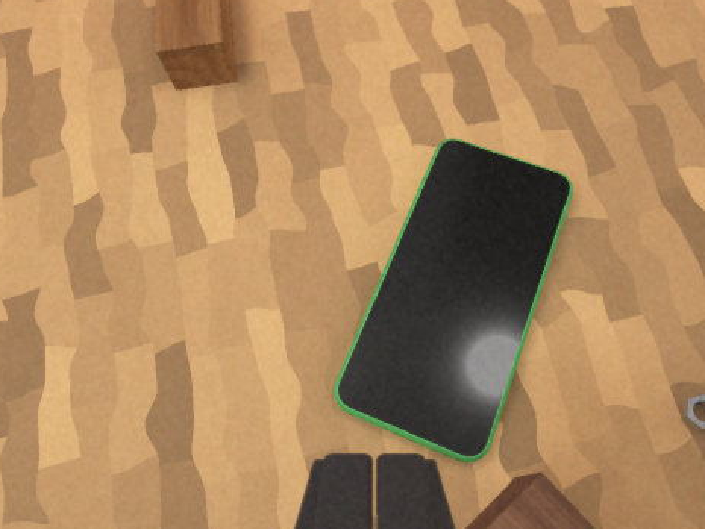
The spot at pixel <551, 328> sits 28 centimetres from the camera.
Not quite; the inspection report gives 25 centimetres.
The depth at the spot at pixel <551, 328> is 25 centimetres.
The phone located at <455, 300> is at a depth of 25 centimetres.
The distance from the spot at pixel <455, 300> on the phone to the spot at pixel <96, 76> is 21 centimetres.
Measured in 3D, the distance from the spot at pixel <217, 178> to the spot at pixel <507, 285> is 14 centimetres.
